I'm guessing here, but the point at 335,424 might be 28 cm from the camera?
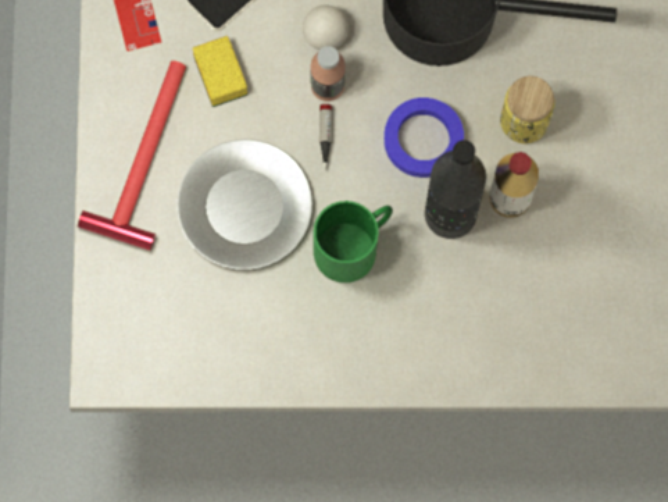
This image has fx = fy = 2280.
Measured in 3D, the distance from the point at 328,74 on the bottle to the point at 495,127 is 27 cm.
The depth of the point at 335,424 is 384 cm.
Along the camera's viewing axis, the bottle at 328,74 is 322 cm out.
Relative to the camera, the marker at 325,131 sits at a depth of 328 cm.
